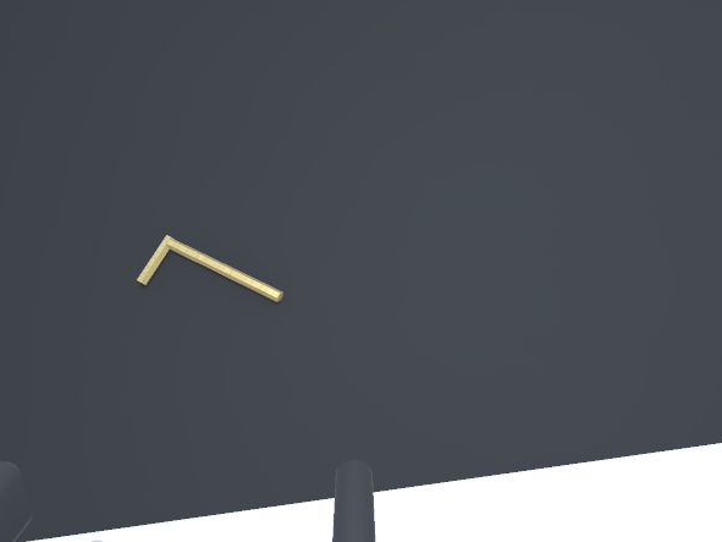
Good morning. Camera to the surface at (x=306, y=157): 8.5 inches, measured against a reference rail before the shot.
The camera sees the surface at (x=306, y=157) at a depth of 8.5 inches.
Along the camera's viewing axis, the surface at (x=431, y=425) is 6.7 inches out.
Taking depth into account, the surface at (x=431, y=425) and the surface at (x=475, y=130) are 5 inches apart.
